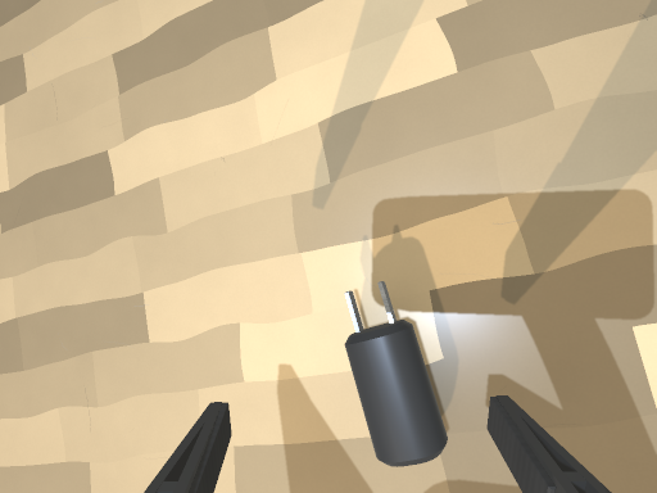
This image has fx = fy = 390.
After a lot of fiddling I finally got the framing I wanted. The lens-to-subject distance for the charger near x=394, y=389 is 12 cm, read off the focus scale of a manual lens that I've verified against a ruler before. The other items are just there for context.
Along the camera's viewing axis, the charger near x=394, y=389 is 12 cm out.
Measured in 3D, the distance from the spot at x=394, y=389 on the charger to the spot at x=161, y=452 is 12 cm.
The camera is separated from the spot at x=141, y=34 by 19 cm.
